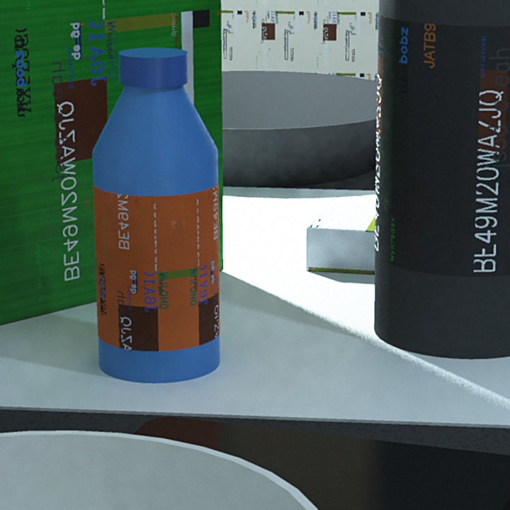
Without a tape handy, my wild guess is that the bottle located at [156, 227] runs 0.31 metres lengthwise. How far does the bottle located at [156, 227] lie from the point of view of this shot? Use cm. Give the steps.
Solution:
True size: about 14.8 cm
Endpoints: (153, 47), (158, 382)
Size in the image = sqrt((158 - 153)^2 + (382 - 47)^2) = 335 px
Focal length: about 1640 px
Depth = focal length * true size / size in the image = 1640 * 14.8 / 335 = 72.5 cm
